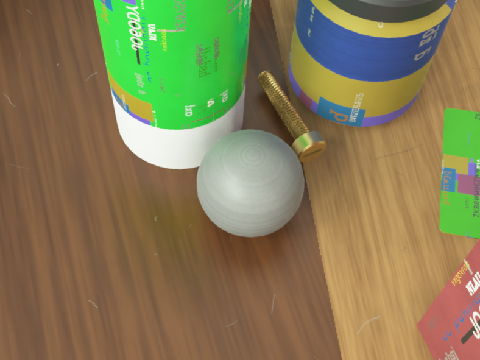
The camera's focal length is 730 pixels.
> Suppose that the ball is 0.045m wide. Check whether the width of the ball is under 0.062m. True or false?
true
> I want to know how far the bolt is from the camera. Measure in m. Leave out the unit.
0.346
